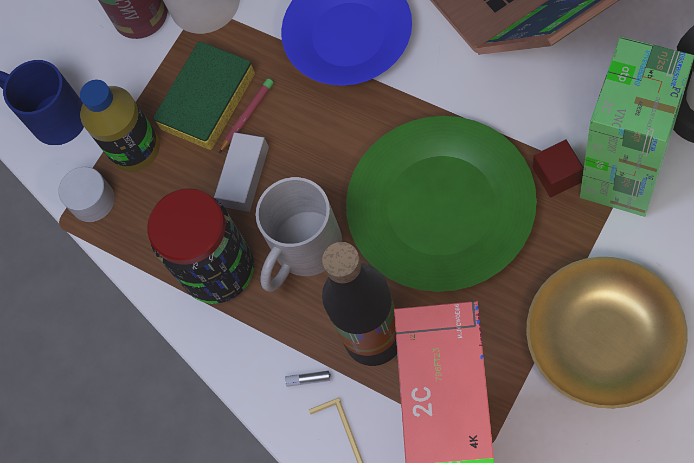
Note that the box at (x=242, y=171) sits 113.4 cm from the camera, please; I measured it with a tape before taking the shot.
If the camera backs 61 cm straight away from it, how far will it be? 174.4 cm.
